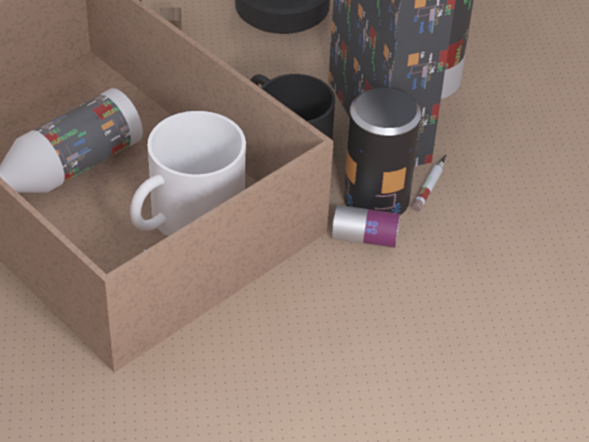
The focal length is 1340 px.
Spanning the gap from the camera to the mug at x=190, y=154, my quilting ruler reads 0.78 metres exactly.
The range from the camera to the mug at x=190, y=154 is 0.78 metres.
